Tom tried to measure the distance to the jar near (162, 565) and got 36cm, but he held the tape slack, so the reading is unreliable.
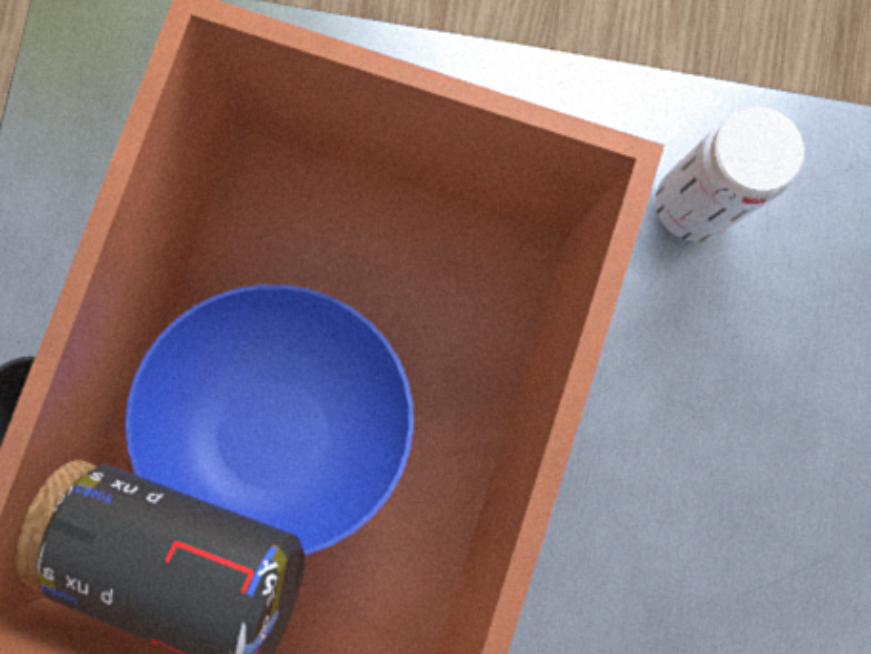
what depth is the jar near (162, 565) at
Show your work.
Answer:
True size ≈ 16.1 cm
Endpoints: (27, 511), (290, 616)
Size in pixels = √((290 - 27)² + (616 - 511)²) = 283 px
Focal length ≈ 1050 px
Depth = focal length · true size / size in pixels = 1050 · 16.1 / 283 = 59.7 cm
